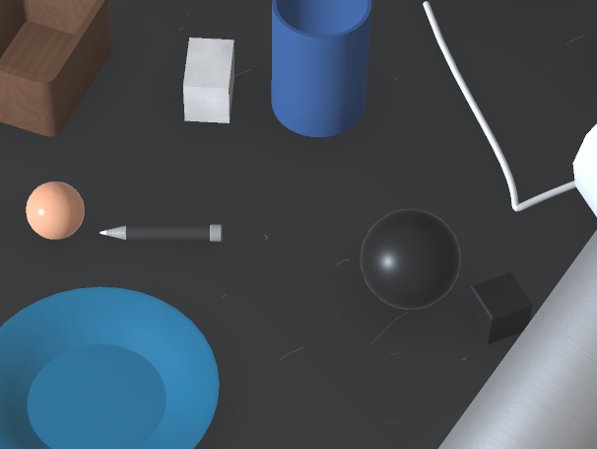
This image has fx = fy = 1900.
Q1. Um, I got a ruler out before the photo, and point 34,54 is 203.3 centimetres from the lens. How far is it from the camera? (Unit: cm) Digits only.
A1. 203.3

